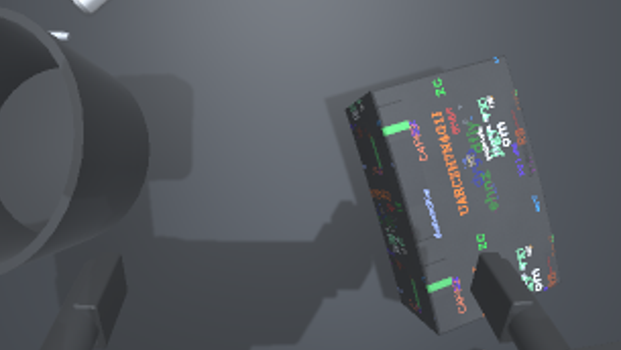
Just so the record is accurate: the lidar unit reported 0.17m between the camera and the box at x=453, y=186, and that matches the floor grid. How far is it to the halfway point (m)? 0.085m
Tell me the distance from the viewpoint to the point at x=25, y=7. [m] 0.199m
